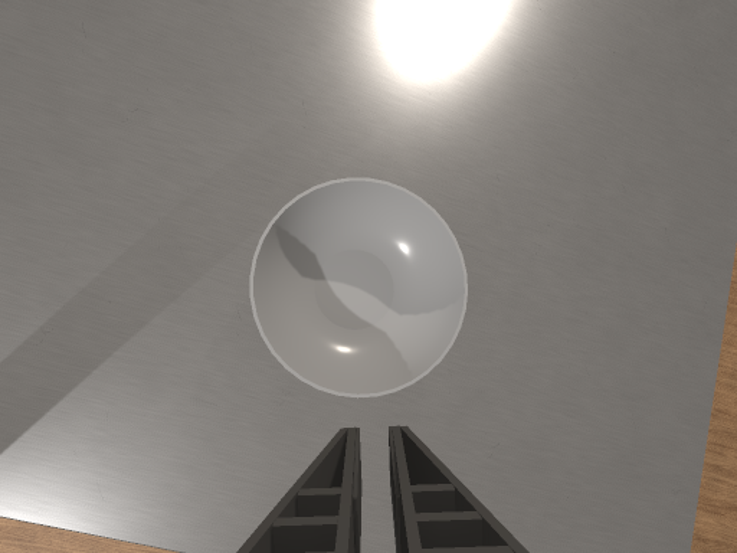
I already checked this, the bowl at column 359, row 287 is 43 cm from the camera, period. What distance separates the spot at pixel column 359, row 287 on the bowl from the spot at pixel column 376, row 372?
about 8.6 cm

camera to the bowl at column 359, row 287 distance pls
43 cm

